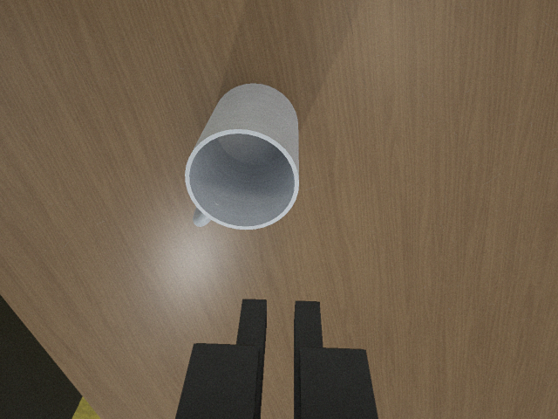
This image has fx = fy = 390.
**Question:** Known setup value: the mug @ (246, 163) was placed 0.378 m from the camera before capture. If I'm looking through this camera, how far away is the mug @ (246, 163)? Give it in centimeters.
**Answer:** 37.8 centimetres.

